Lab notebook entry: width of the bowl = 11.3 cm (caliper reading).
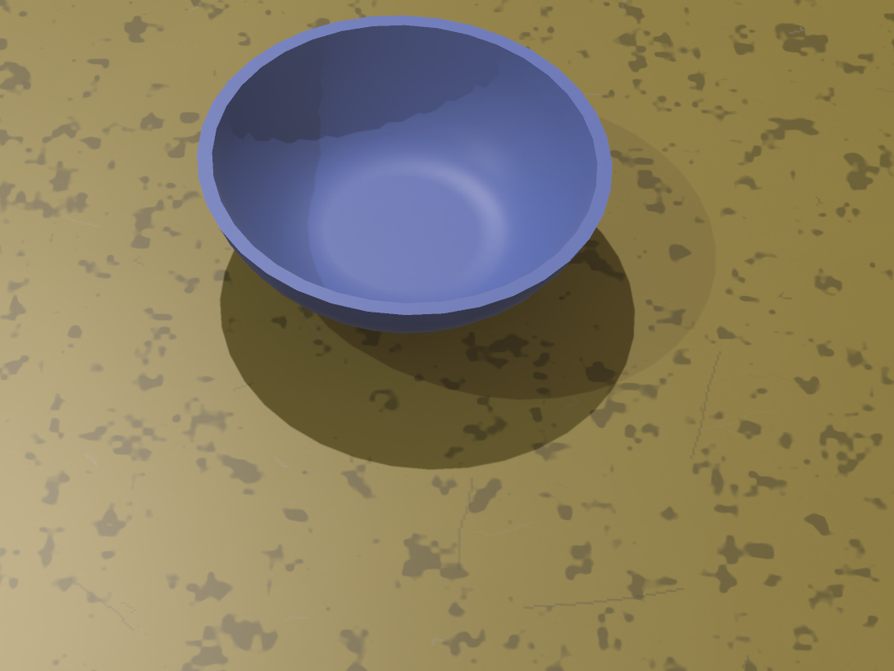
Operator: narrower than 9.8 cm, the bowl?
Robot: No
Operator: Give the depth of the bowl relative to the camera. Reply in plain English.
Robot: The depth of the bowl is 79.2 cm.
